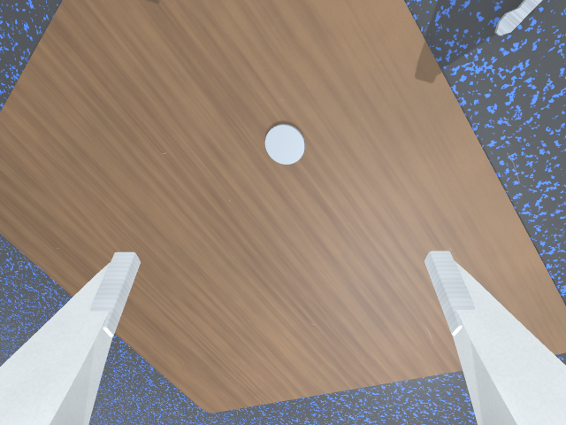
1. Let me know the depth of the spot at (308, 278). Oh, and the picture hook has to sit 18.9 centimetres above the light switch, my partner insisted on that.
22.7 centimetres
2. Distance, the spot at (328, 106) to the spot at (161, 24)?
9.5 centimetres
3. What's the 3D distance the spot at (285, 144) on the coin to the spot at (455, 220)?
10.2 centimetres
